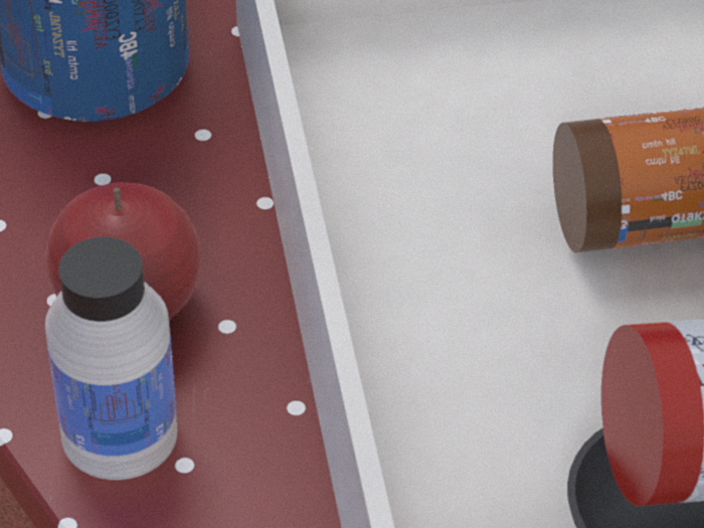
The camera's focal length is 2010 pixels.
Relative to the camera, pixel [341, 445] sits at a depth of 73 cm.
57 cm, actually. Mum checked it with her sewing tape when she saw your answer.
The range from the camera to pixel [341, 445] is 57 cm.
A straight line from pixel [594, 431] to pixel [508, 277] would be 7 cm long.
